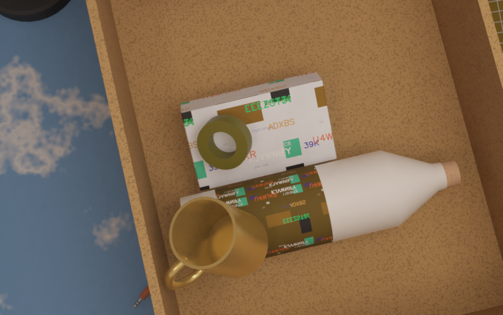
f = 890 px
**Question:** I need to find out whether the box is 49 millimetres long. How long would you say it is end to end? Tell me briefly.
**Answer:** The span of the box along its longest direction is 161 millimetres.

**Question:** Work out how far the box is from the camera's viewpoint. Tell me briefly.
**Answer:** The box is at a depth of 999 millimetres.

